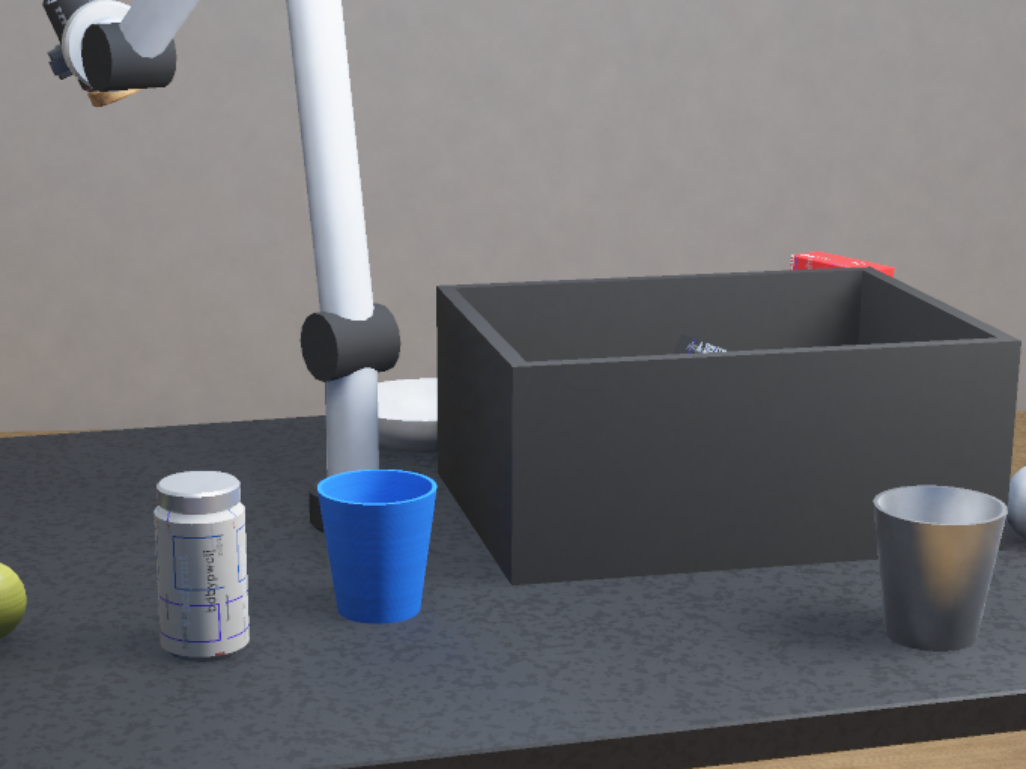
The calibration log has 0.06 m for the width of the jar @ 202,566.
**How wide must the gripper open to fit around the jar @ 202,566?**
0.06 m

